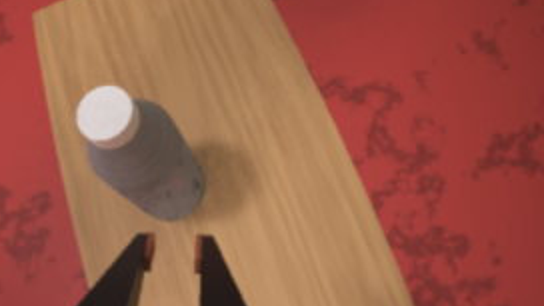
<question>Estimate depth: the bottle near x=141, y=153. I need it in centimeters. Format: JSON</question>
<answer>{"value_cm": 25.2}</answer>
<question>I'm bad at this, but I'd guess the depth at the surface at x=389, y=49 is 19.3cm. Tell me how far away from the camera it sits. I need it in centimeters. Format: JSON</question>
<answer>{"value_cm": 39.7}</answer>
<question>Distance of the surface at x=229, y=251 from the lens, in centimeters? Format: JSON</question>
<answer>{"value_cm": 35}</answer>
